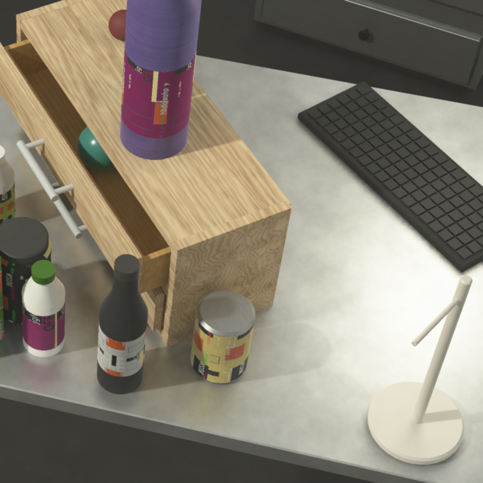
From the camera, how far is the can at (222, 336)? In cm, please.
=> 180 centimetres.
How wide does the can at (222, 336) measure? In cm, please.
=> 7 centimetres.
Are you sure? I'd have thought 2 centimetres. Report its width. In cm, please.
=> 7 centimetres.
